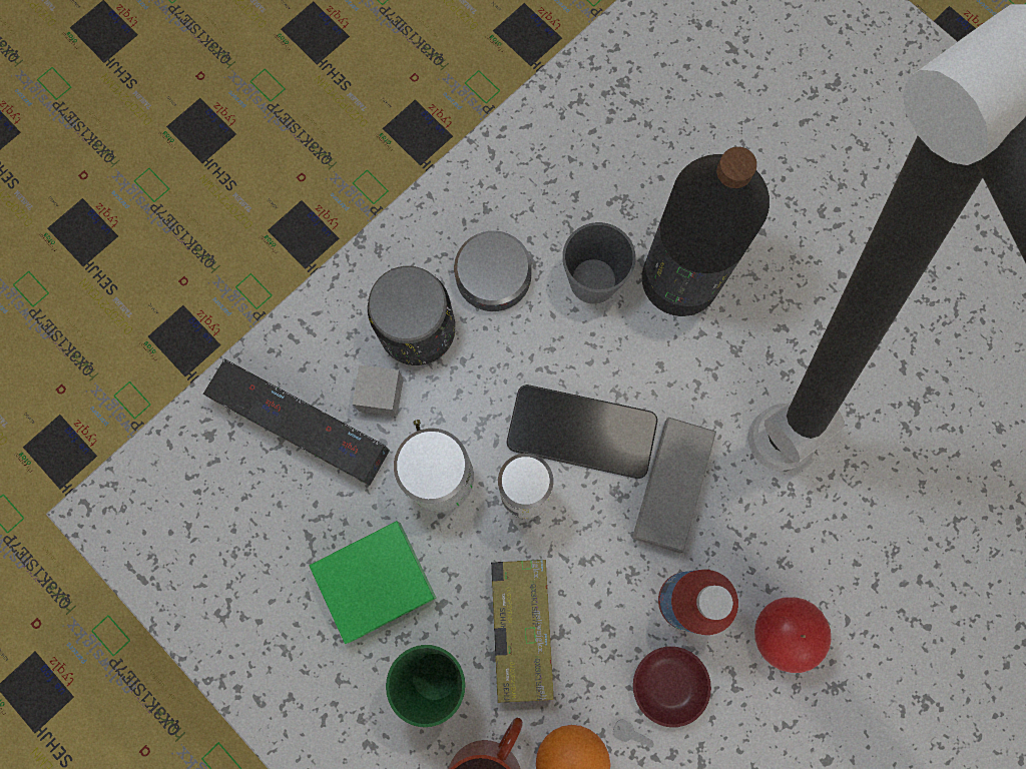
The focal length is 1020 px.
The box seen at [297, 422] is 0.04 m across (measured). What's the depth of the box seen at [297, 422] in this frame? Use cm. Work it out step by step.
Real span = 4.0 cm (given)
Edge pixels: (286, 440), (306, 403)
Apparent span = √((306 − 286)² + (440 − 403)²) = 42 px
Depth = focal length × real span / apparent span = 1020 × 4.0 / 42 = 97.1 cm
